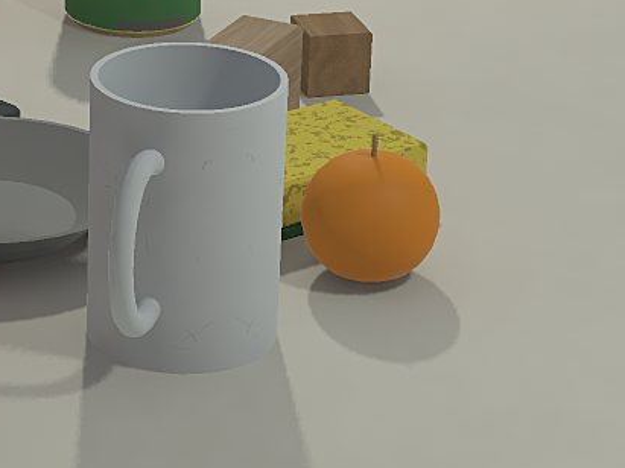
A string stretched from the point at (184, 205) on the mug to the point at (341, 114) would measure 0.232 m.
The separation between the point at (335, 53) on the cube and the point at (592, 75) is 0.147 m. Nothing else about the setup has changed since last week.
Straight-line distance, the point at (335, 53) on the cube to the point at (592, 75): 0.147 m.
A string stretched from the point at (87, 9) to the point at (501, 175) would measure 0.272 m.
